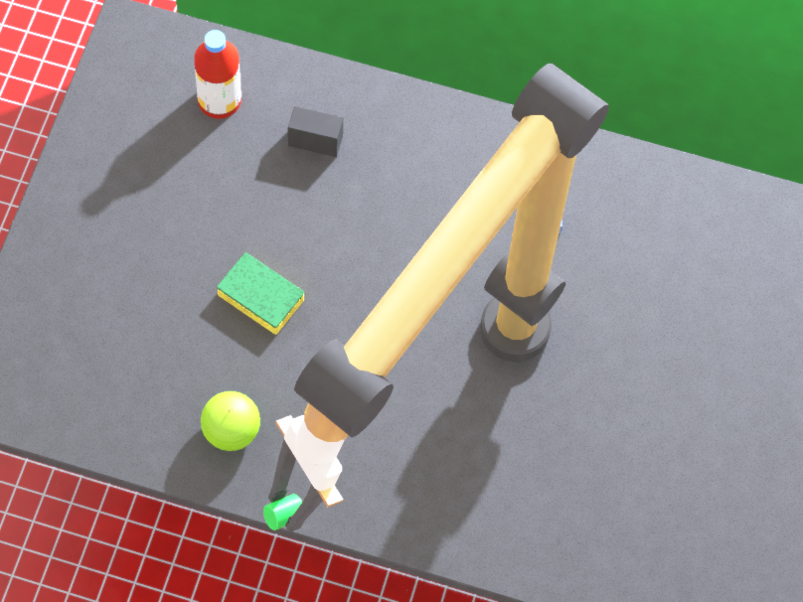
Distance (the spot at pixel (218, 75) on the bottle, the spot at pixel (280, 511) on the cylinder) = 2.5 feet
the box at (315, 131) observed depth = 10.4 feet
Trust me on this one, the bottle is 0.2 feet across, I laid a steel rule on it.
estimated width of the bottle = 0.2 feet
